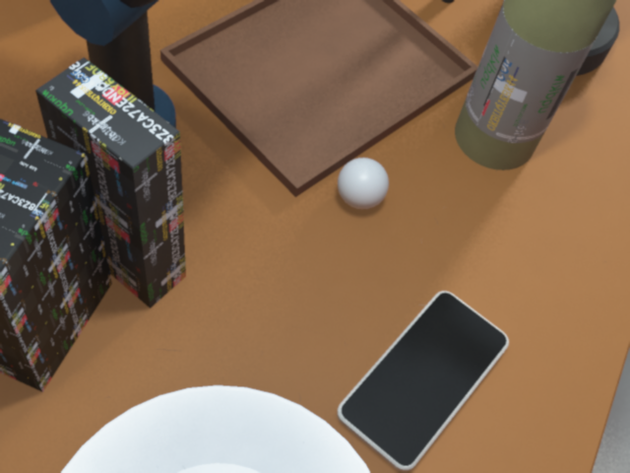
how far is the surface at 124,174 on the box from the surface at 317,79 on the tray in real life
0.321 m.
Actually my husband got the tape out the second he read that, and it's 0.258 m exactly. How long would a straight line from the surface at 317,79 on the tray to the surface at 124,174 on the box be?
0.258 m.
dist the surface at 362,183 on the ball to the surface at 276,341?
0.118 m.
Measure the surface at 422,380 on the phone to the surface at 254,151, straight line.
0.198 m.
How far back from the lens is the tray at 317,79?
0.632 m.
